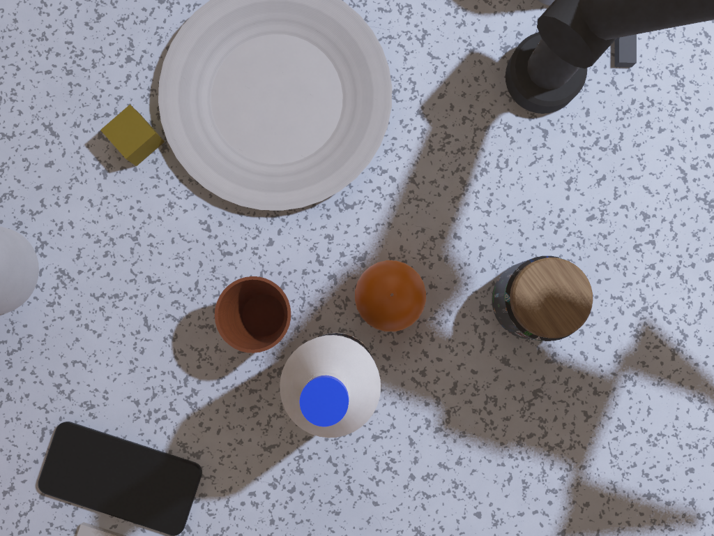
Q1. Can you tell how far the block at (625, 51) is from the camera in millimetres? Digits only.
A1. 800

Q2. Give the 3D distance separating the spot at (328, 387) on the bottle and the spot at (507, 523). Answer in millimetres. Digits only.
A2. 376

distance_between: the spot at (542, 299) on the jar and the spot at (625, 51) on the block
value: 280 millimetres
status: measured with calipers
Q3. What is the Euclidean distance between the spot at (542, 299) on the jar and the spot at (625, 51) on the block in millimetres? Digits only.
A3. 280

